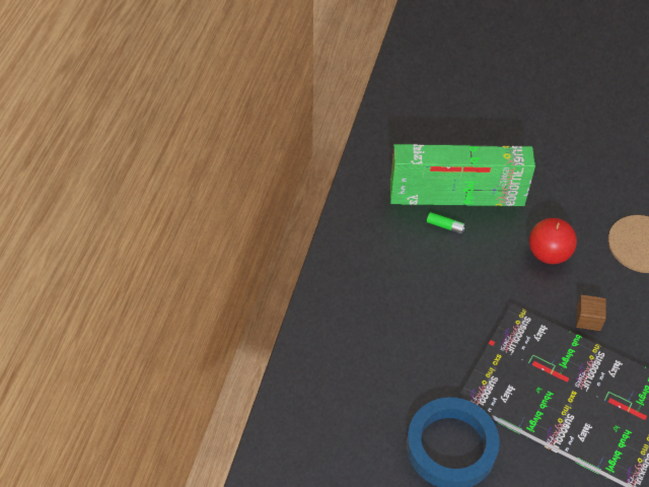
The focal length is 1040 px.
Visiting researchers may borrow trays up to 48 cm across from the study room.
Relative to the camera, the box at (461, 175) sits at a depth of 138 cm.
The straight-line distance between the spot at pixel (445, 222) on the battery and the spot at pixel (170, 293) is 46 cm.
